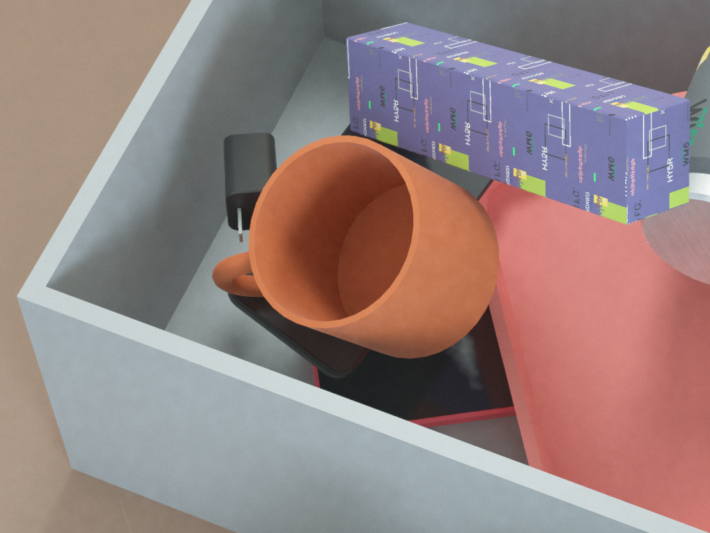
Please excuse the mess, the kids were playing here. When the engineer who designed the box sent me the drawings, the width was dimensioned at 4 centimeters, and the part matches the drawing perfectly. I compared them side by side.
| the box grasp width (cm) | 4 |
